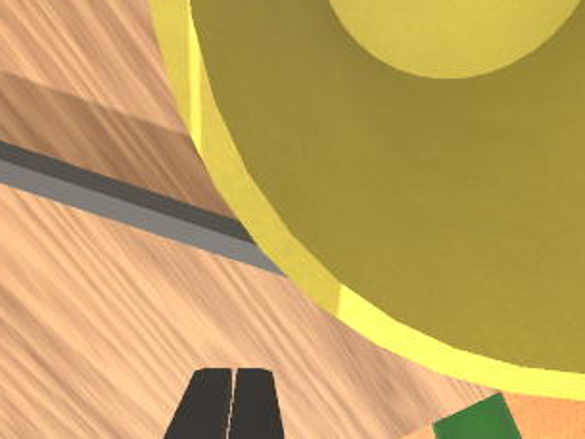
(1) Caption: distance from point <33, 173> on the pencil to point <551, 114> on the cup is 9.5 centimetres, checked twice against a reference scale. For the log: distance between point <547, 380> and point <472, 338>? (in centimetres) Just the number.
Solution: 0.8
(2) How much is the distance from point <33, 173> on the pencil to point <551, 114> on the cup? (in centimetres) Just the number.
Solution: 9.5
